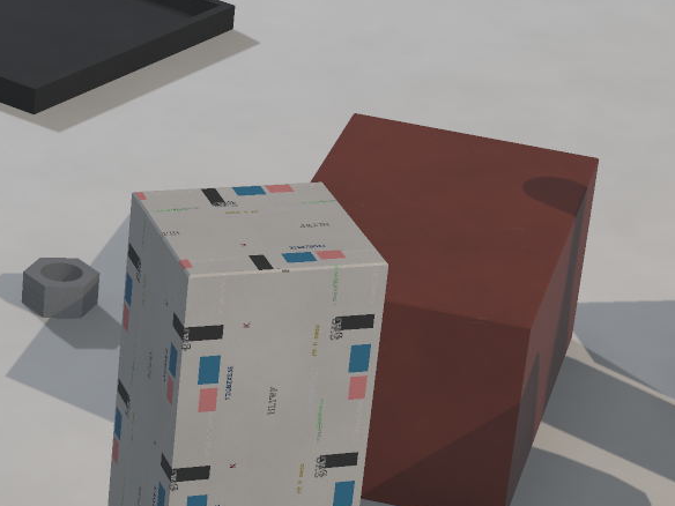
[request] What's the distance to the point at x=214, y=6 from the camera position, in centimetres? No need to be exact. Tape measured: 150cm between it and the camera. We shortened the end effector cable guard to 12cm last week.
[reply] 150cm
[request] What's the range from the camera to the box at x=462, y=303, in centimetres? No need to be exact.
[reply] 104cm
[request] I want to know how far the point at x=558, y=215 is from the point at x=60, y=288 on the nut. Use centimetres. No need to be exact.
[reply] 21cm
